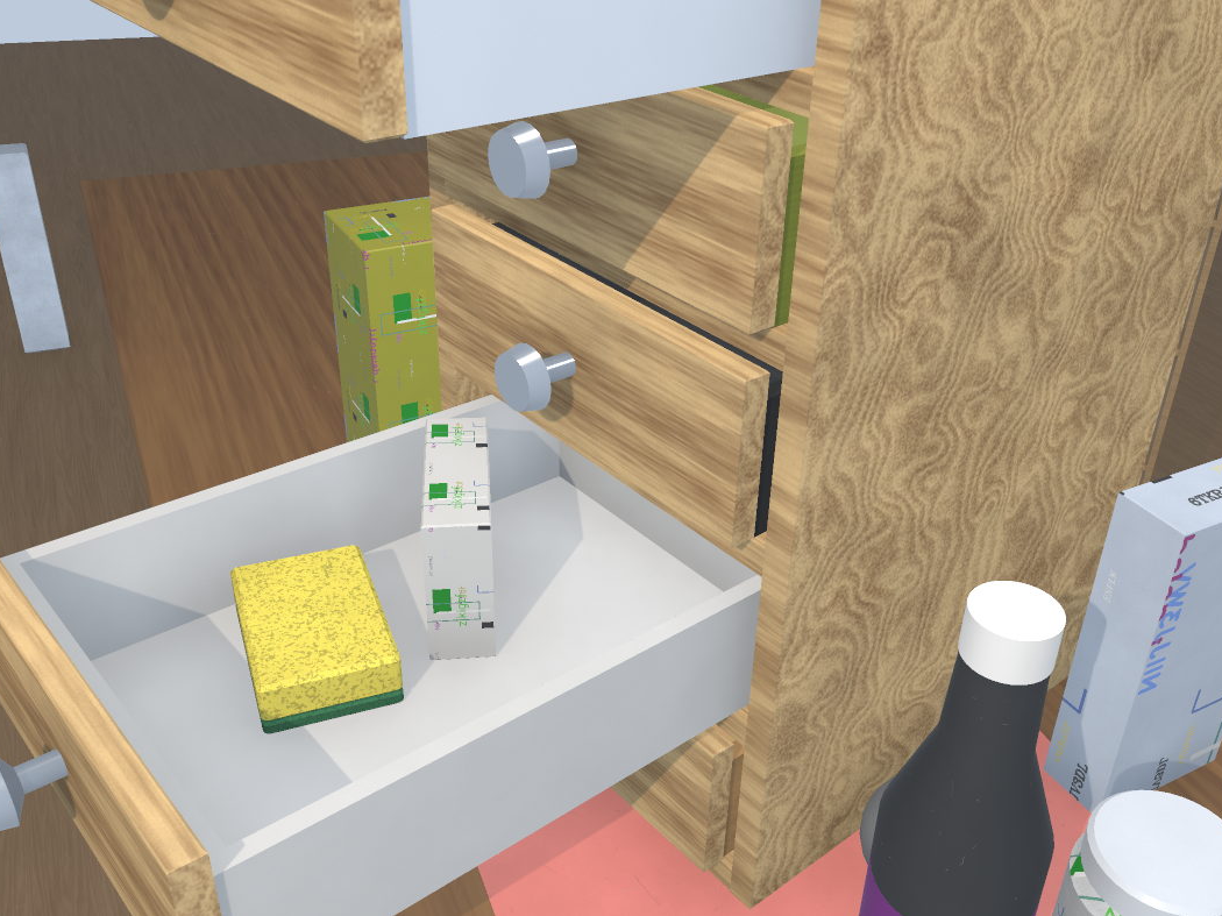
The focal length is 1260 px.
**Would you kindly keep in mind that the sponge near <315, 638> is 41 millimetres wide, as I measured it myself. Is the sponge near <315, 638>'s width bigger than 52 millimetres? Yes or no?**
No.

